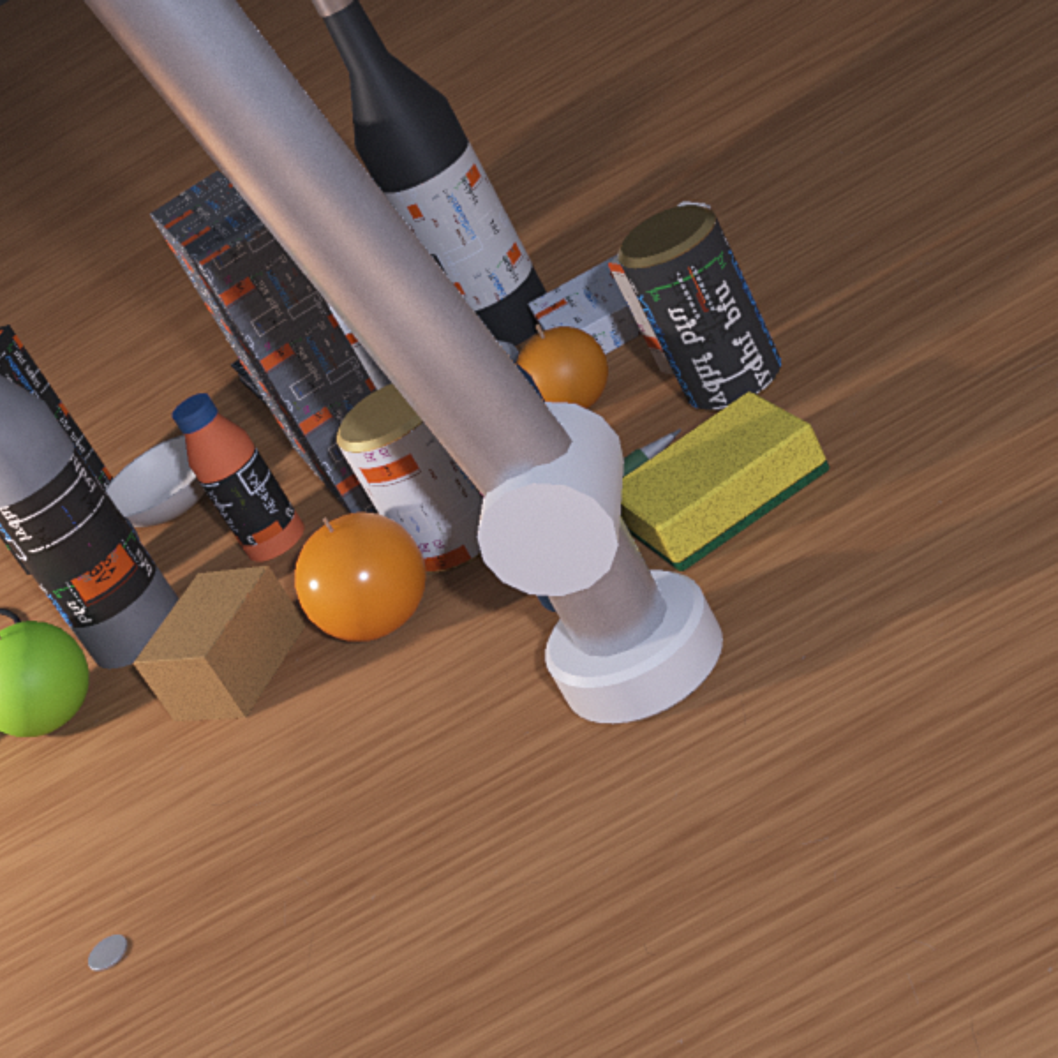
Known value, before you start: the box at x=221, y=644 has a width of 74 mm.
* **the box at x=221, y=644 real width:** 74 mm
